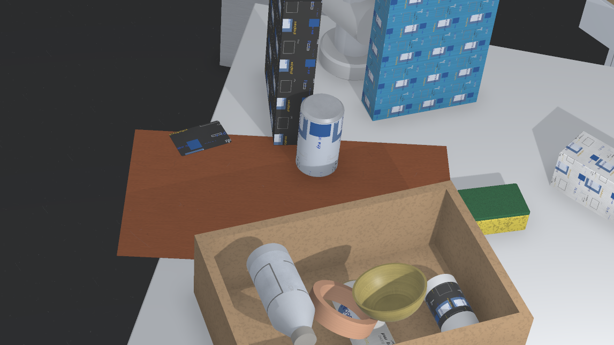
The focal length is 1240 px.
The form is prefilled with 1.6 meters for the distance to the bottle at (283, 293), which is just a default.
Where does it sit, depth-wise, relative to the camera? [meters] 1.57 meters
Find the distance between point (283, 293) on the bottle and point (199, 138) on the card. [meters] 0.47 meters
